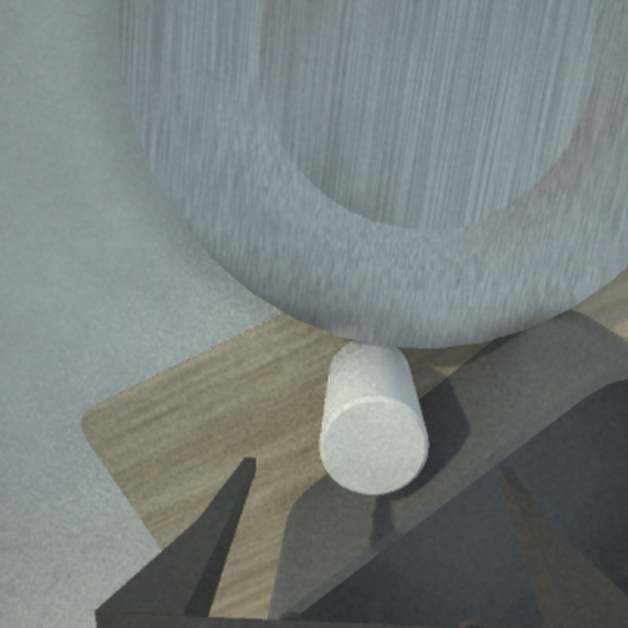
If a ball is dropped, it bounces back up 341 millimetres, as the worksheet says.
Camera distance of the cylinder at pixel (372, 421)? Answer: 179 millimetres
